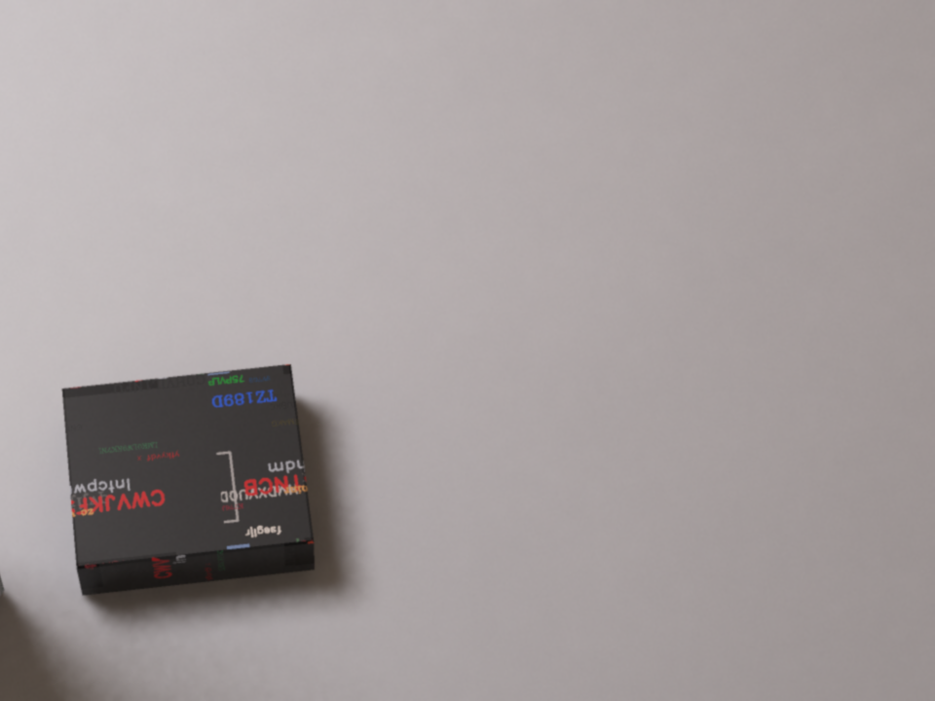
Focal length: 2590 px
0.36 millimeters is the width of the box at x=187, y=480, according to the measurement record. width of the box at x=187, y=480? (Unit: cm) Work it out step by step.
0.36 millimeters can't be right, so I'll go by the picture.
Distance ≈ 84.4 cm
Edges: (70, 492), (303, 466)
Size in pixels = √((303 − 70)² + (492 − 466)²) = 234 px
Physical size = distance × size in pixels / focal length = 84.4 × 234 / 2590 = 7.6 cm
